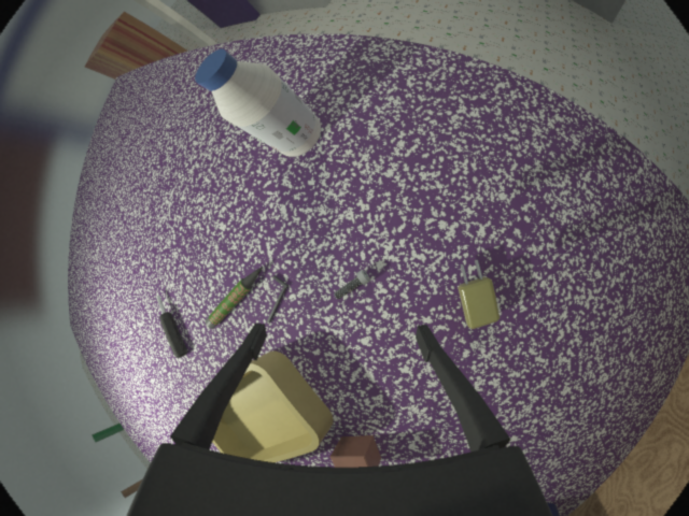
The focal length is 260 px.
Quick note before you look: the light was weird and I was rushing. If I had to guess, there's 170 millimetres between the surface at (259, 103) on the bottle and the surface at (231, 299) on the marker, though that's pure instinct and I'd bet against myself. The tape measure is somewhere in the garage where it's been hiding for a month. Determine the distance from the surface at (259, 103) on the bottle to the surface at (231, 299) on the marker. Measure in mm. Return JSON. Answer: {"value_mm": 199}
